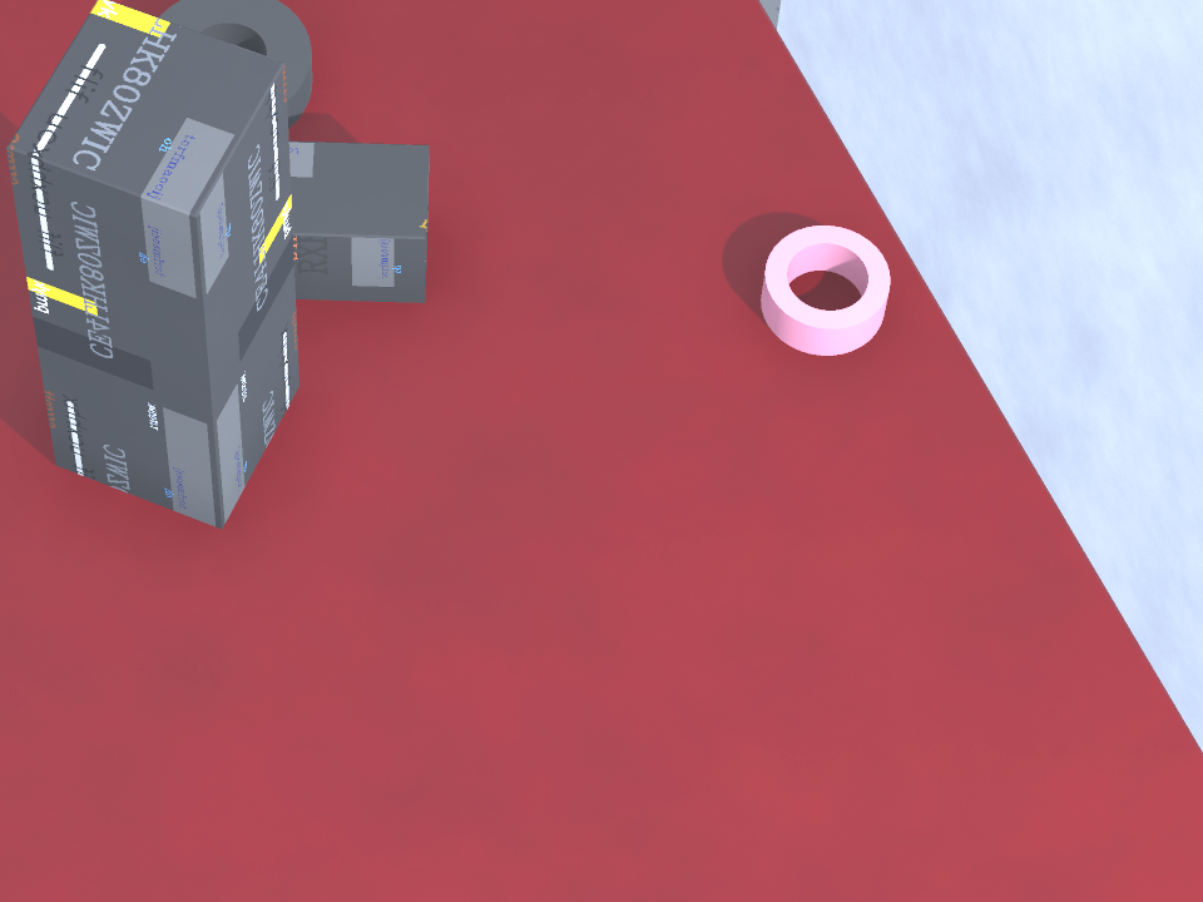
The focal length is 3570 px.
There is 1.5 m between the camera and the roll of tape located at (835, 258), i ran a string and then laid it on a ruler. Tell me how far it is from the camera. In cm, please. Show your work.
Depth = 150.0 cm (as stated)
No estimate is needed, so the answer is 150.0 cm.
